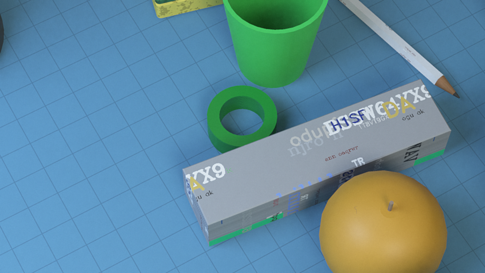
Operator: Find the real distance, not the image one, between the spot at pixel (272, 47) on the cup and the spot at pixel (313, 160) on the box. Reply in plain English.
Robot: That's roughly 3.2 inches.
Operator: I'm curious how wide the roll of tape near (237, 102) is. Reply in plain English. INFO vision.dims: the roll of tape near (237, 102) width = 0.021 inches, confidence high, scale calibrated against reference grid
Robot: Roughly 2 inches. The 0.021 inches figure must have the wrong number or unit.
